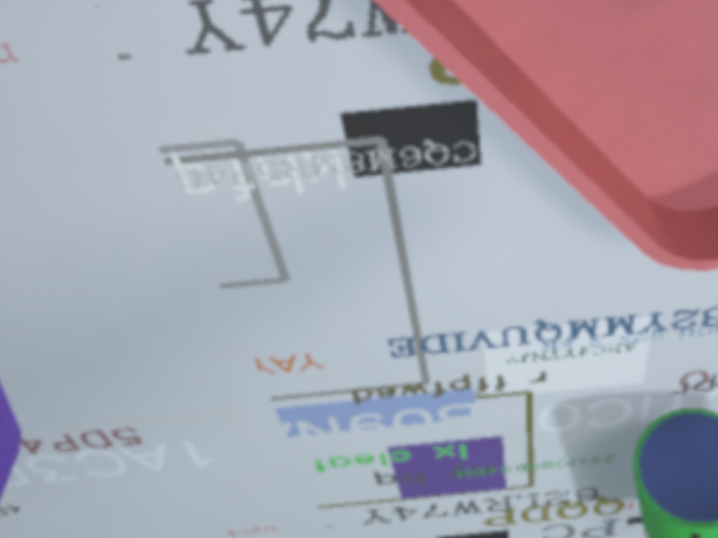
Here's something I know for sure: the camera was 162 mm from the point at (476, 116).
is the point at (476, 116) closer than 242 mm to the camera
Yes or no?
yes

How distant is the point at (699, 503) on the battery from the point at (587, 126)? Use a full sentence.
The distance from the point at (699, 503) on the battery to the point at (587, 126) is 124 mm.

